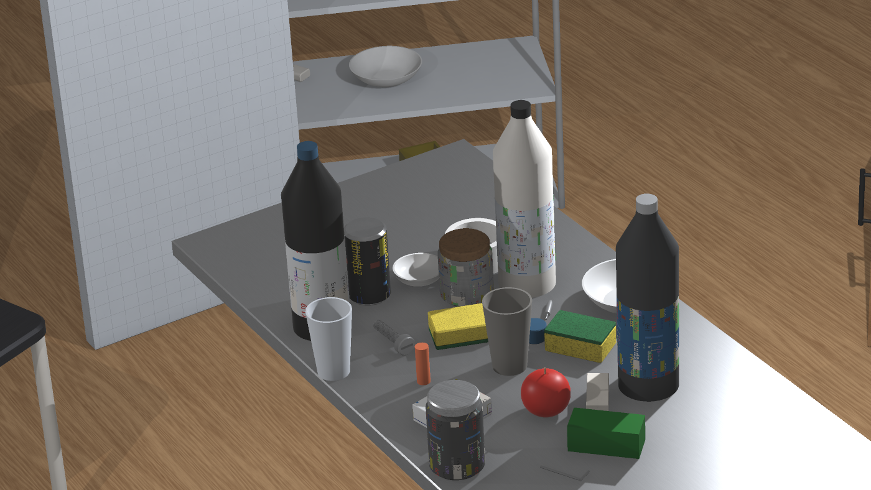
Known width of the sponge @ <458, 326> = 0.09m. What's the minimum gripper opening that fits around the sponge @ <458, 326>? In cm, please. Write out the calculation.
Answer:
Real span = 9.0 cm (your figure)
Answer: 9.0 cm
